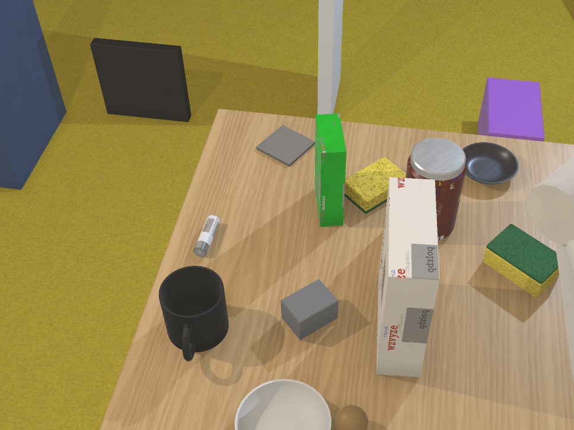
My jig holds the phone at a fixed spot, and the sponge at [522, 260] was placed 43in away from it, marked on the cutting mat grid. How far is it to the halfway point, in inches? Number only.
21.5

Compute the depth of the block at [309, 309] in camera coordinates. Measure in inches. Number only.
40.8

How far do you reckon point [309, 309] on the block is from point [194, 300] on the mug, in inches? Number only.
6.9

